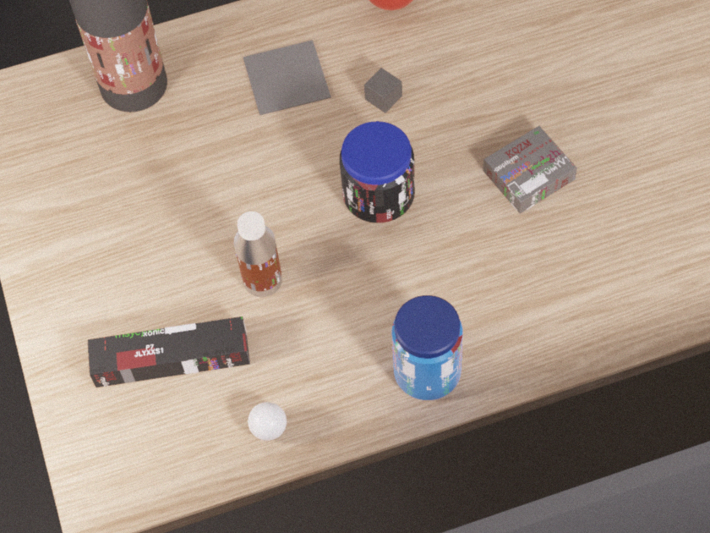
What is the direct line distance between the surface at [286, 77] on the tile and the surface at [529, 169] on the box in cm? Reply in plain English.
About 34 cm, straight-line.
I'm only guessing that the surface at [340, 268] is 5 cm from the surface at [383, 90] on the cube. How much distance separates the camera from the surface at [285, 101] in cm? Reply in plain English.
189 cm.
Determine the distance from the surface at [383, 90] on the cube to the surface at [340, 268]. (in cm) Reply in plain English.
Roughly 24 cm.
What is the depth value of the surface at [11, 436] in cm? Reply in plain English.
248 cm from the camera.
